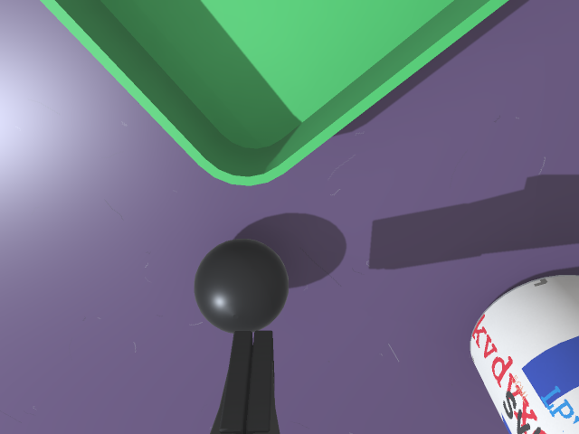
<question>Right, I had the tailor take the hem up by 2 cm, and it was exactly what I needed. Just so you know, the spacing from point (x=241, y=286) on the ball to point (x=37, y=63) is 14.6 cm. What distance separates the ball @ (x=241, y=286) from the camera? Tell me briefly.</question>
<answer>That's 20 cm.</answer>
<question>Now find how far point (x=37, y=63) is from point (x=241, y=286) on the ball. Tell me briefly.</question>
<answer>From what you told me, 14.6 cm.</answer>
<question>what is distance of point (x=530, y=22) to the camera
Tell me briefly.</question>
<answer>The camera is 18.8 cm from point (x=530, y=22).</answer>
